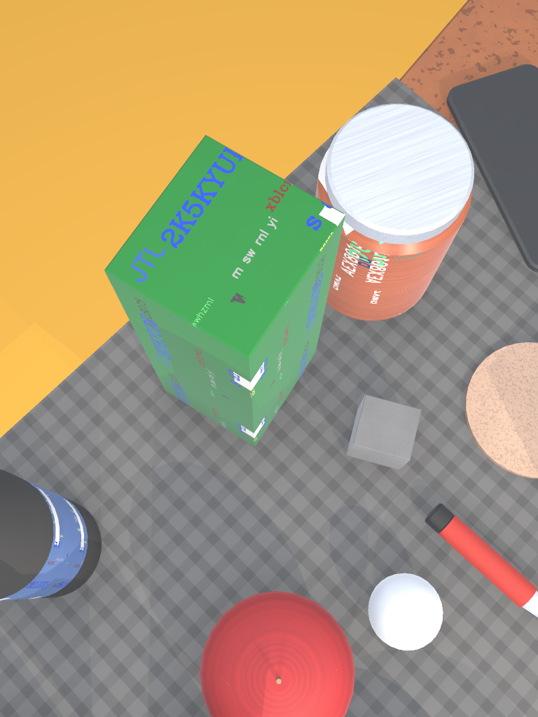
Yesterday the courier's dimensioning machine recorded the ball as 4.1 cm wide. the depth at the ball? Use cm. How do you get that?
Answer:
Actual size ≈ 4.1 cm (given)
Edges: (368, 611), (442, 611)
Size in pixels = 442 − 368 = 74 px
Focal length ≈ 780 px
Distance = focal length × actual size ÷ size in pixels = 780 × 4.1 ÷ 74 = 43.2 cm
